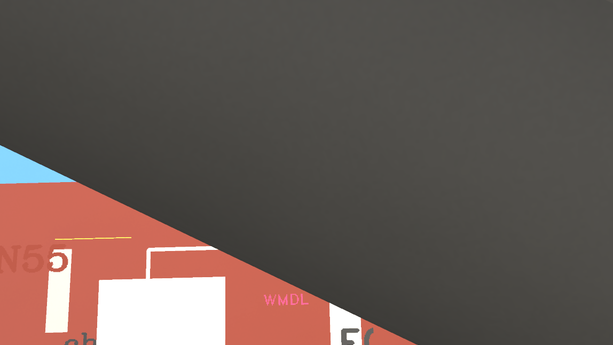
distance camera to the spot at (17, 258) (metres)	0.49
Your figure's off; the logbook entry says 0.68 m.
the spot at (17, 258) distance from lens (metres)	0.68
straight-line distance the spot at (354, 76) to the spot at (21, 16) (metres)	0.046
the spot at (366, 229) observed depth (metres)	0.167
